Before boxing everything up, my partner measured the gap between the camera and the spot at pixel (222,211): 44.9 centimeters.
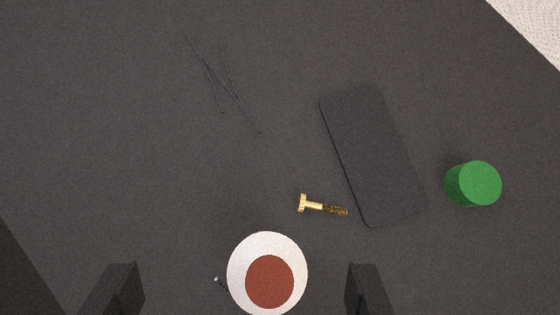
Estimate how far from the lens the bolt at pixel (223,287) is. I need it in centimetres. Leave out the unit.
42.2

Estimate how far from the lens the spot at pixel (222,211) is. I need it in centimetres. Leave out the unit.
44.9

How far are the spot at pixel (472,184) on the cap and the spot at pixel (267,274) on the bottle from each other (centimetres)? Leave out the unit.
34.8

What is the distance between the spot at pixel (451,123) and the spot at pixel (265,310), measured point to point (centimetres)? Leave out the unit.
41.4

